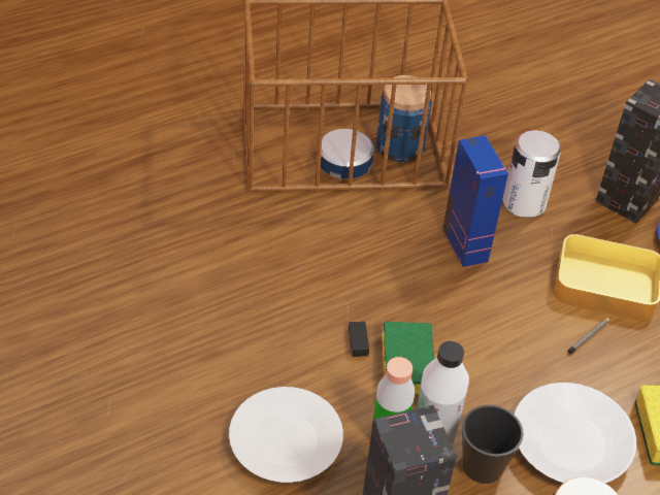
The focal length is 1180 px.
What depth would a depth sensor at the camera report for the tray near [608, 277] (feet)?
Maybe 5.5 feet.
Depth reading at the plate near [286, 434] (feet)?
The depth is 4.8 feet.
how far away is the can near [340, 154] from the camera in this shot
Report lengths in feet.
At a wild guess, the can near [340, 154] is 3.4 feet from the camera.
I'd estimate 5.9 feet.
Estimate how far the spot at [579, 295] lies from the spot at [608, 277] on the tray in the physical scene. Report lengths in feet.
Estimated: 0.3 feet.
